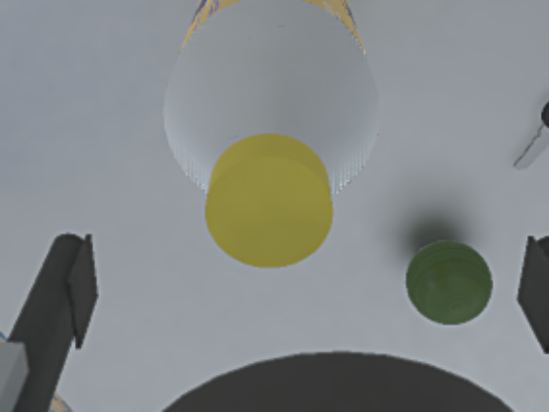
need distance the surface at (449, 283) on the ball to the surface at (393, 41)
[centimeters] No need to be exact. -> 12 cm
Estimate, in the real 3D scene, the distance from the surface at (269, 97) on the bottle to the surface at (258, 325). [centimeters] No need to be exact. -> 26 cm
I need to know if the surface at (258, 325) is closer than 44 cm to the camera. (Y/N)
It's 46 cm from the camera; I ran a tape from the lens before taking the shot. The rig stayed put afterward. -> N
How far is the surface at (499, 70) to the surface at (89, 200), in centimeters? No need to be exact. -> 23 cm
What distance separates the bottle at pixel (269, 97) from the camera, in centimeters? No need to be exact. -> 20 cm
